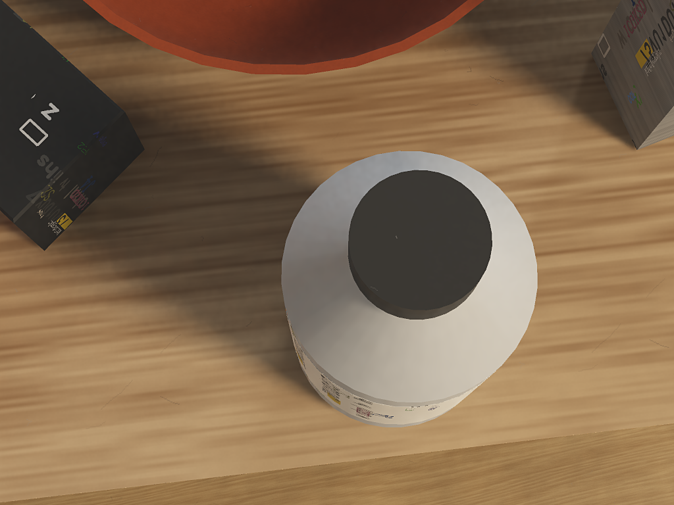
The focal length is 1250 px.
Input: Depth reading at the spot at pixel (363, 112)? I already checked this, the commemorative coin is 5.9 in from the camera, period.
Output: 15.7 in
